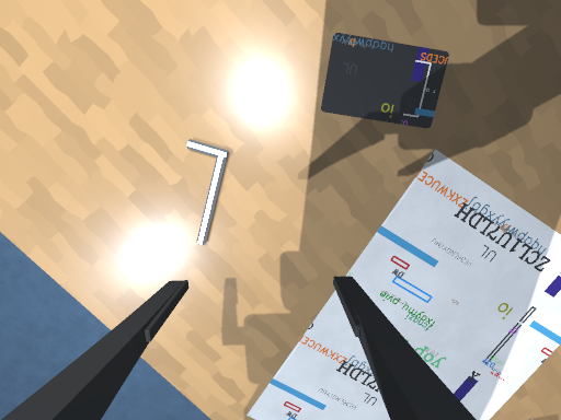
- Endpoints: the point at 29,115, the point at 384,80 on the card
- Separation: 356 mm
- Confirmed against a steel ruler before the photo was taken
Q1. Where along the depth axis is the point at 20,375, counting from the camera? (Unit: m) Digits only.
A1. 1.425

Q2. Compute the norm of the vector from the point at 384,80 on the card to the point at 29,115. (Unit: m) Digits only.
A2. 0.356

